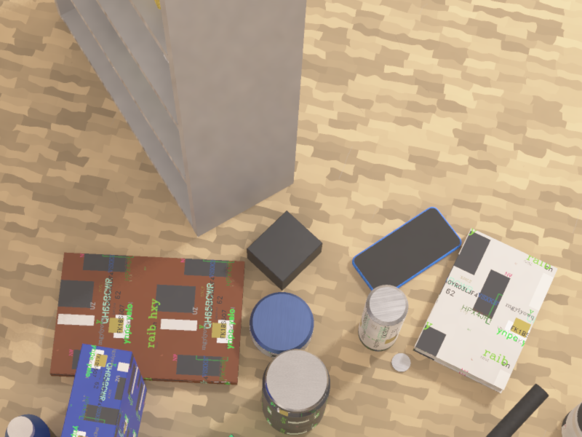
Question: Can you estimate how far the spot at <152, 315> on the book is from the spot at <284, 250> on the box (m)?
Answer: 0.2 m

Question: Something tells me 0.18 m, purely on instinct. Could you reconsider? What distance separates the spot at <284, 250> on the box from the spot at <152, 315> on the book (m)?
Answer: 0.2 m

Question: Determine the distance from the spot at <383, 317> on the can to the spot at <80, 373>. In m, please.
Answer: 0.37 m

